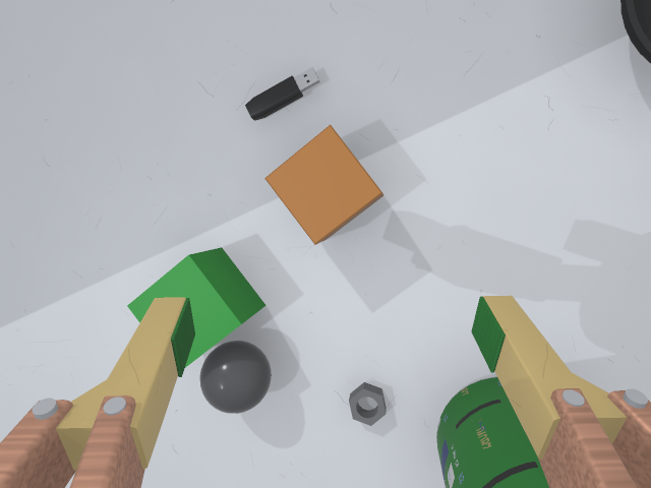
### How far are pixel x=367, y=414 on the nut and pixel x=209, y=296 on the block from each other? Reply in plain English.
Approximately 0.116 meters.

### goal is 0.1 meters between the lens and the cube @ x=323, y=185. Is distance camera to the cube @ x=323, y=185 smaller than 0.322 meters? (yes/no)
yes

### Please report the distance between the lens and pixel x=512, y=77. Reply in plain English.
It's about 0.235 meters away.

